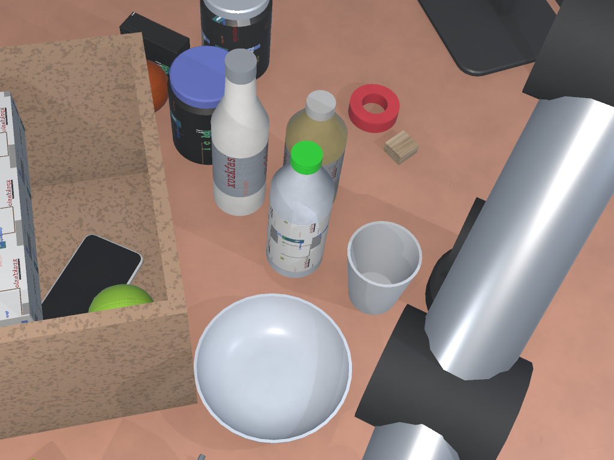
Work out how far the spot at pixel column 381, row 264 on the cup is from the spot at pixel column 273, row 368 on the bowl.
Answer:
16.6 cm.
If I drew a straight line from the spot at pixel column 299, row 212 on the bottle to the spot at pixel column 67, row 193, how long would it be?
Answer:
30.5 cm.
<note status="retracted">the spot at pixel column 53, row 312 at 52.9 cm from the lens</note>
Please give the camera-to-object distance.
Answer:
89.3 cm.
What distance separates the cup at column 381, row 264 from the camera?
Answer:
94 cm.
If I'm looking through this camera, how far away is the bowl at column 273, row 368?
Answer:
88.7 cm.
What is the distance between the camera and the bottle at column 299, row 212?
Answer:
83 cm.
